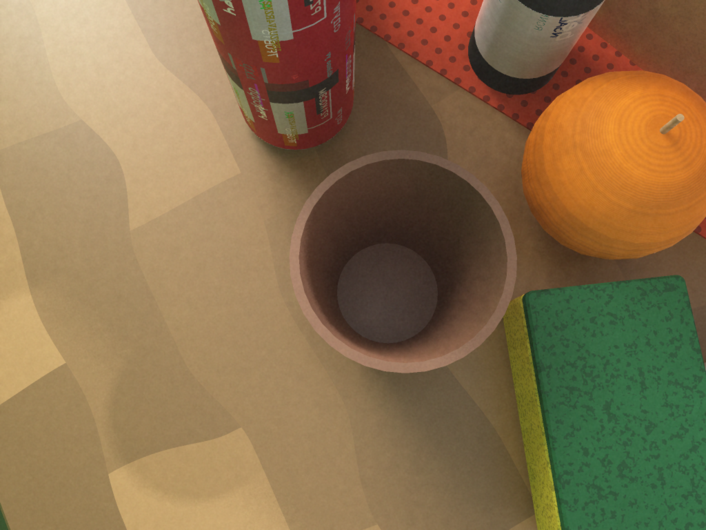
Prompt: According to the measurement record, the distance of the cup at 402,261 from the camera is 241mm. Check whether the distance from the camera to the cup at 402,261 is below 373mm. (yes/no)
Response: yes

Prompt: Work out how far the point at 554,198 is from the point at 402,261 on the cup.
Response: 66mm

